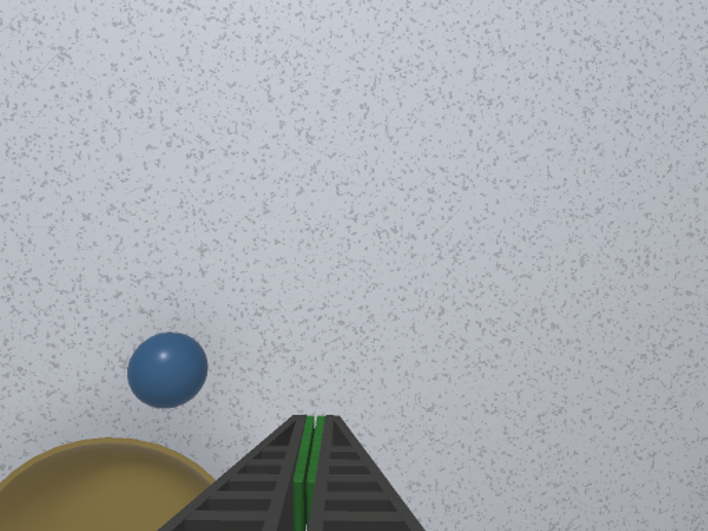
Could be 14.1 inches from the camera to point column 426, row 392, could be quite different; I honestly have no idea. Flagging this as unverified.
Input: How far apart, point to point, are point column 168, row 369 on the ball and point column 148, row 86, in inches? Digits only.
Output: 6
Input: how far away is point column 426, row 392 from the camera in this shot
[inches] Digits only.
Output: 10.8
